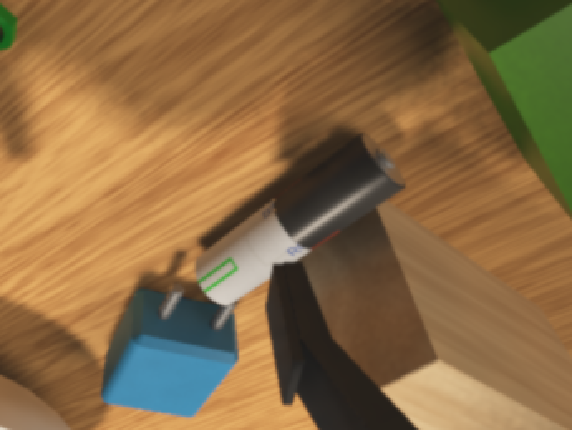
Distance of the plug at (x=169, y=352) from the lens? 6.7 inches
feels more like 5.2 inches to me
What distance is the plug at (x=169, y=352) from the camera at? 6.7 inches
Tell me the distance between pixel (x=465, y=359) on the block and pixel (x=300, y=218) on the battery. 2 inches
